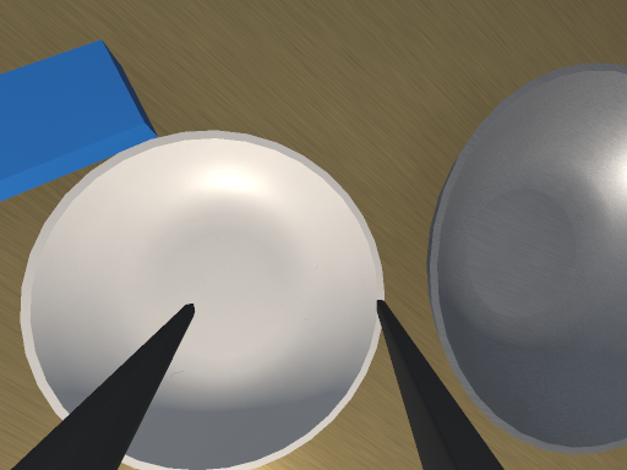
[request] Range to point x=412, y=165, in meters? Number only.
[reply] 0.171
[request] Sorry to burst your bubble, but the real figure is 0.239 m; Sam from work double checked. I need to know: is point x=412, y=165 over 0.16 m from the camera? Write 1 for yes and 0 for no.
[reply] 1
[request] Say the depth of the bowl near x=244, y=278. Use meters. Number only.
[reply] 0.212
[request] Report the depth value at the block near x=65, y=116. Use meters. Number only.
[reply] 0.167
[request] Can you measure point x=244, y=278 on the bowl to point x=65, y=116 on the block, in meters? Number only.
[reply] 0.124
